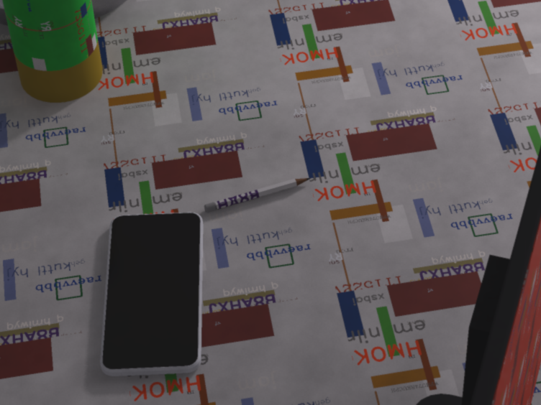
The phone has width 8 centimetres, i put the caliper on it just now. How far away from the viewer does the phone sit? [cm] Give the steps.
Actual span ~ 8.0 cm (your figure)
Endpoints: (105, 293), (202, 295)
Span in the image = sqrt((202 - 105)**2 + (295 - 293)**2) = 97 px
Focal length ~ 1500 px
Depth = focal length * actual span / span in the image = 1500 * 8.0 / 97 = 123.7 cm
